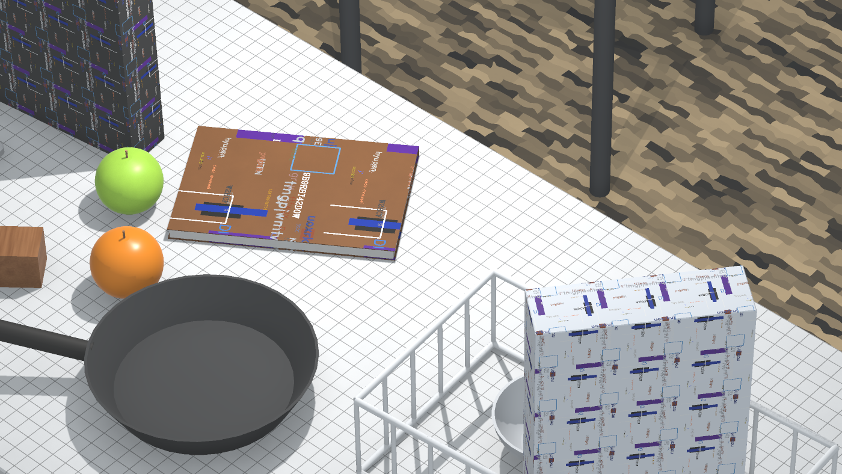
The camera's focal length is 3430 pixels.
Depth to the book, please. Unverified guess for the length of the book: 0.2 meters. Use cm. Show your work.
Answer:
Real size ≈ 25.0 cm
Edges: (181, 181), (407, 203)
Size in pixels = √((407 − 181)² + (203 − 181)²) = 227 px
Distance from the camera = focal length × real size ÷ size in pixels = 3430 × 25.0 ÷ 227 = 377.8 cm
